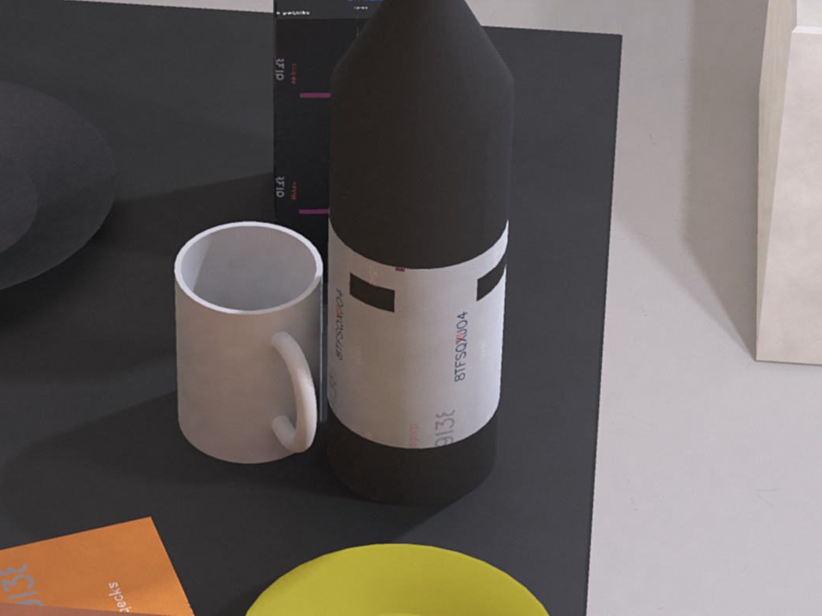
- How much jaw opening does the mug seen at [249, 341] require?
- 0.07 metres
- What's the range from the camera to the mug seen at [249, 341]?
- 1.8 metres
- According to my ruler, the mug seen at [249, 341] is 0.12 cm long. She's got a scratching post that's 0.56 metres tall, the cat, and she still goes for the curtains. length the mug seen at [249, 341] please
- About 0.12 metres, going by the photo. Is 0.12 cm a typo?
